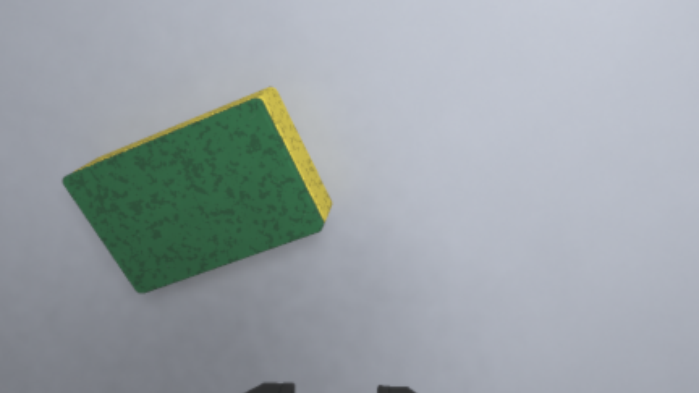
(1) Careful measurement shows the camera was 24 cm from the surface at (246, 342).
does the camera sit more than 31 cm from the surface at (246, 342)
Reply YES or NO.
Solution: NO
